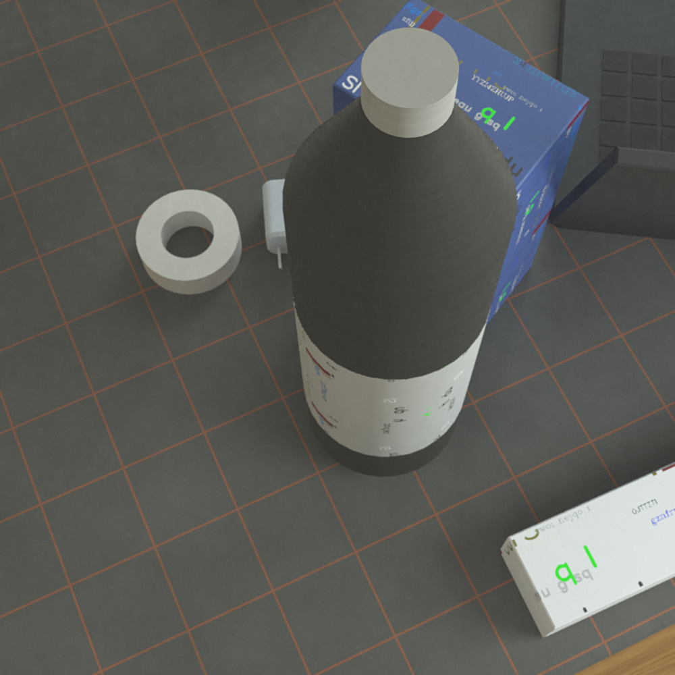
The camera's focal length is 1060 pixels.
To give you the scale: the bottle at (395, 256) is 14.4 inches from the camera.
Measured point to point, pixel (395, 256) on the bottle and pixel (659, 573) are 10.4 inches apart.
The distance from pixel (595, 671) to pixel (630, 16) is 31.6 inches.
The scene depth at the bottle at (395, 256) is 14.4 inches.
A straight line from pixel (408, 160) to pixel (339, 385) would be 6.2 inches long.
